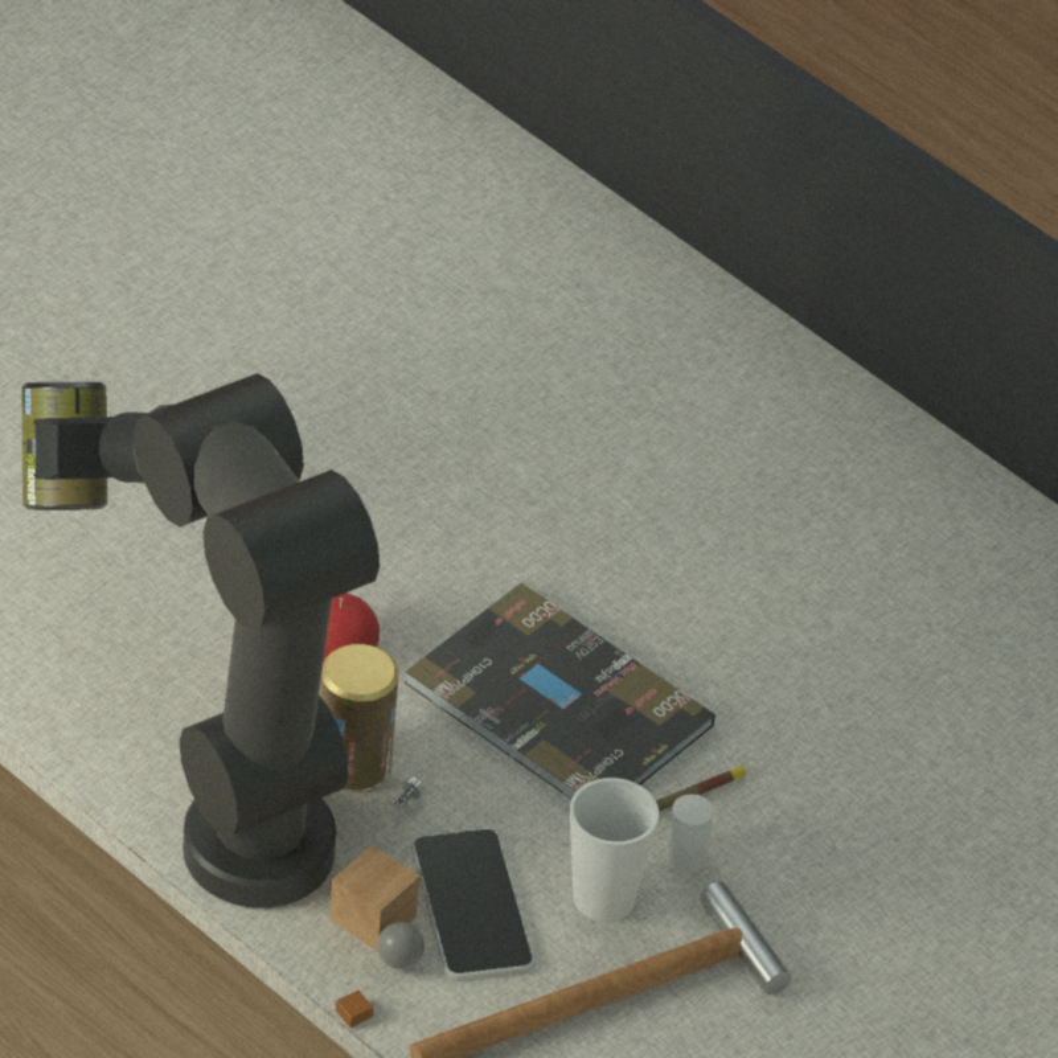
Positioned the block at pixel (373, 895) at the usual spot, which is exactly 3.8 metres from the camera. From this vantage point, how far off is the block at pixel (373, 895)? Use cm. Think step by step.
Depth ≈ 380.0 cm, as given
So the depth is 380.0 cm.
